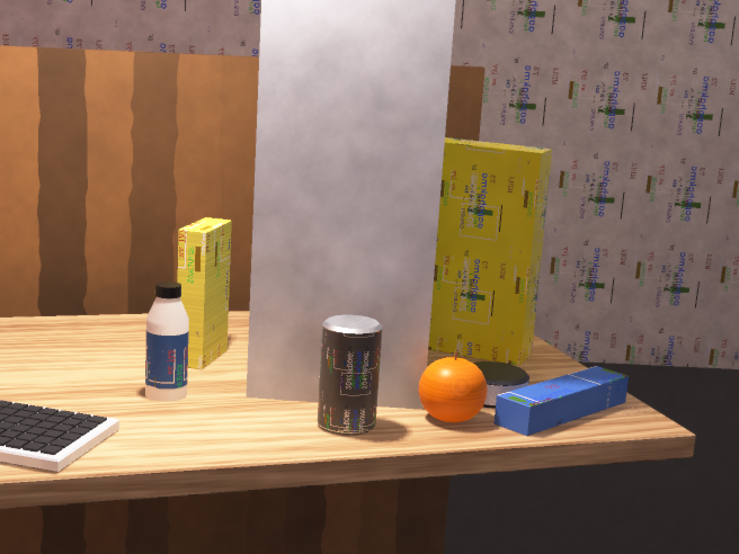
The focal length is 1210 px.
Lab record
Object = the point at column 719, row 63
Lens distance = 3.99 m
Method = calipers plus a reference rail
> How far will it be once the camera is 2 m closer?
1.99 m.
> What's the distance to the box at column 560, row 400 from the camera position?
1.4 m.
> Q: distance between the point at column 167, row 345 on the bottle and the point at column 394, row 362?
0.26 m.
